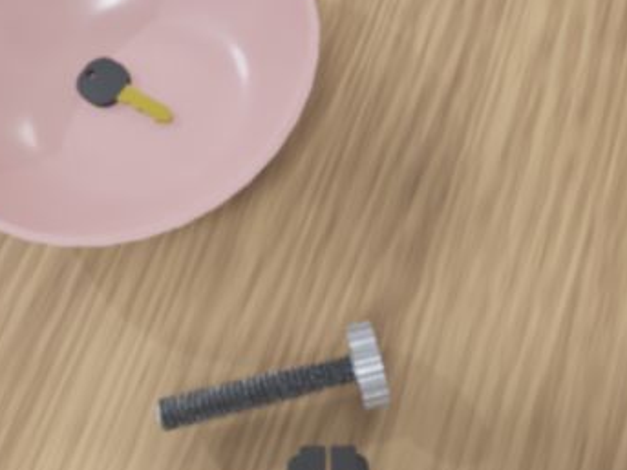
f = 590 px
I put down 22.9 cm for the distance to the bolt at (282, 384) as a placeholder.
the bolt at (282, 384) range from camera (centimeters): 19.3
